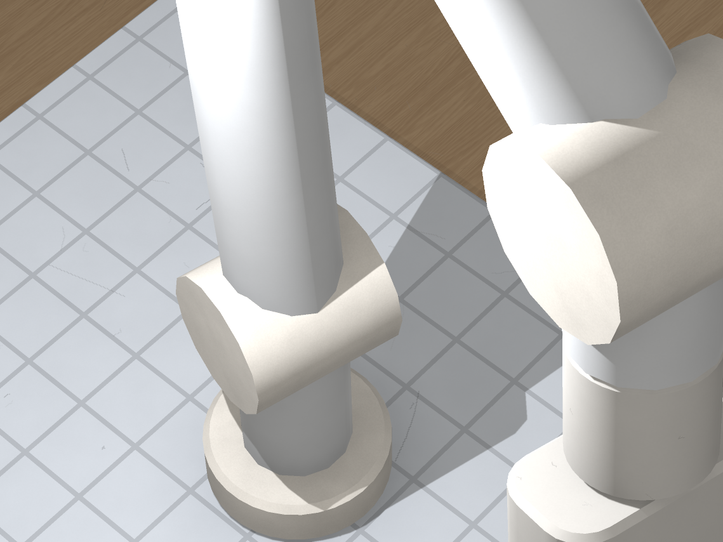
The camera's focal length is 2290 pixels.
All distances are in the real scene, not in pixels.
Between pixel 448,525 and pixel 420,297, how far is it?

0.16 metres

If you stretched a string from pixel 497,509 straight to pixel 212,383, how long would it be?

0.19 metres

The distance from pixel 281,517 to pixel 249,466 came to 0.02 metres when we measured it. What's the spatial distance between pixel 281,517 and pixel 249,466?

0.02 metres

